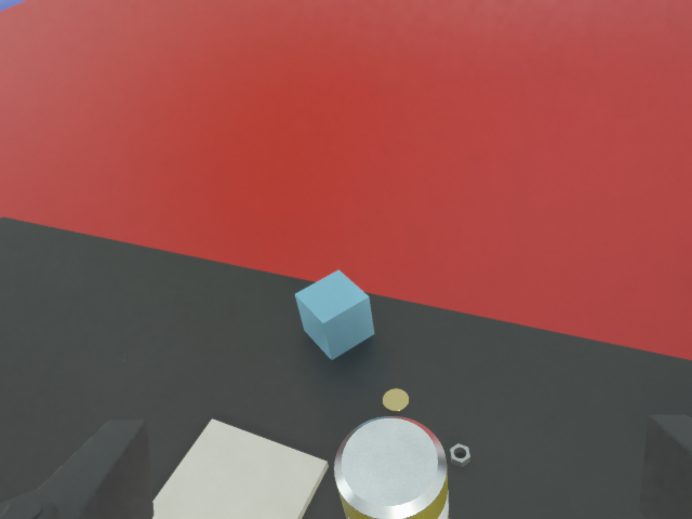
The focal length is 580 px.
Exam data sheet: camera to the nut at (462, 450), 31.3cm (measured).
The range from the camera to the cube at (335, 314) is 35.9cm.
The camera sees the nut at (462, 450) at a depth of 31.3cm.
